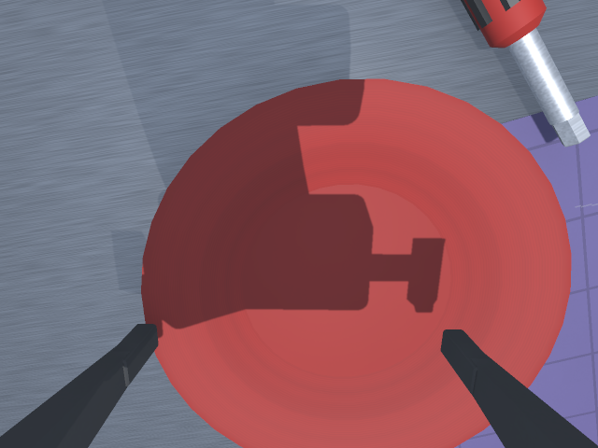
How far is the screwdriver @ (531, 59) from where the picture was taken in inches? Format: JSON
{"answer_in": 3.9}
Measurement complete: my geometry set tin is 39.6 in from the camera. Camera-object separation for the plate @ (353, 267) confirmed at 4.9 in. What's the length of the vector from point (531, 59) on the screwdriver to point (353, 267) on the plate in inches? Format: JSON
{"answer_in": 3.7}
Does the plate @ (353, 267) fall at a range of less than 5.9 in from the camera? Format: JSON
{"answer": true}
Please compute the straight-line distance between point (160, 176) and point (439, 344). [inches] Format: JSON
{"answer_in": 5.4}
